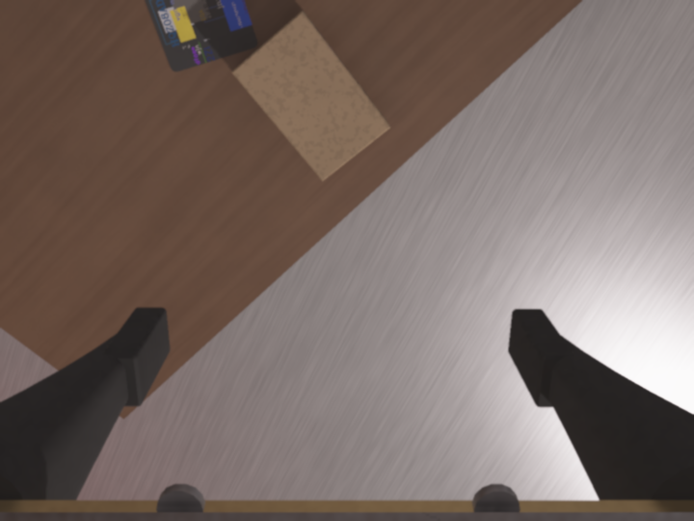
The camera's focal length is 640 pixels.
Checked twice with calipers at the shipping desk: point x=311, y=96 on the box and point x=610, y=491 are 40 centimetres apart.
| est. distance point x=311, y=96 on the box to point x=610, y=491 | 40 centimetres |
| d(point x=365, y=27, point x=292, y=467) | 42.5 centimetres |
